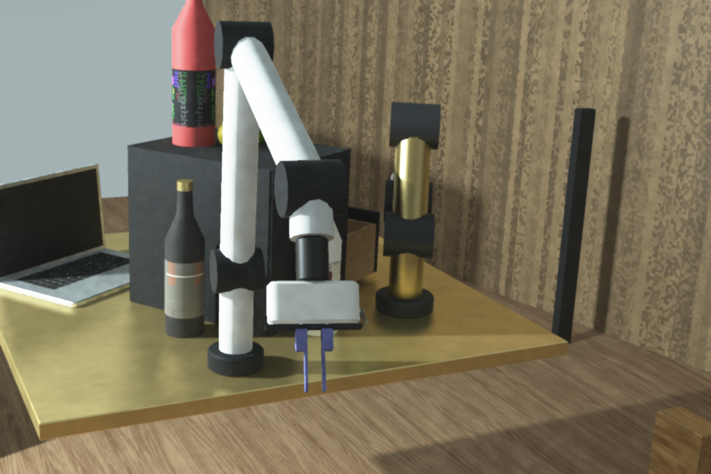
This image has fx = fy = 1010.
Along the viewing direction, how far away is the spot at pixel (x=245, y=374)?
1.78m.
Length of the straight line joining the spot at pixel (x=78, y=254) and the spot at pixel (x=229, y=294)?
Around 0.76m, point to point.
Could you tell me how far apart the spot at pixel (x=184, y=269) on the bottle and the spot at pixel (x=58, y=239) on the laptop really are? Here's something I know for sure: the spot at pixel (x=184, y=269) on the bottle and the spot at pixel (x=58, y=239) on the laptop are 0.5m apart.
From what you told me, 0.5m.
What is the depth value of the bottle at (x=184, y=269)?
The depth is 1.74m.
